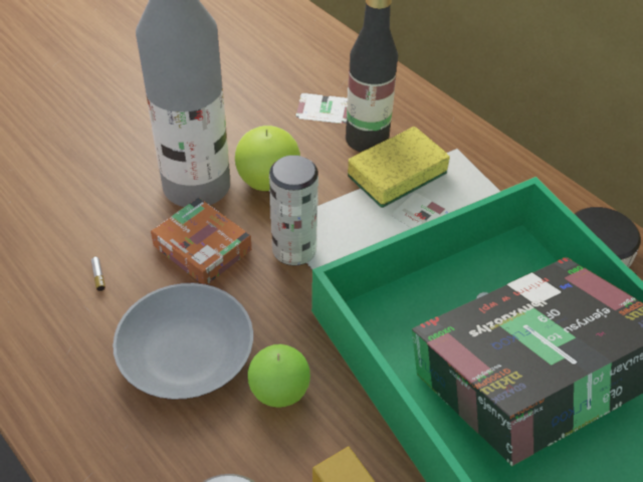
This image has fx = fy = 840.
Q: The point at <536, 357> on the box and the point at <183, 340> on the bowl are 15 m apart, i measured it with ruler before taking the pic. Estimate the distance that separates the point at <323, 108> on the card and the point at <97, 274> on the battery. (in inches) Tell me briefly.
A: I'd say 16 in.
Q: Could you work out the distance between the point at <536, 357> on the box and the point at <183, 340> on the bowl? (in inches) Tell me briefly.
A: Roughly 14.7 in. The 15 m figure must have the wrong number or unit.
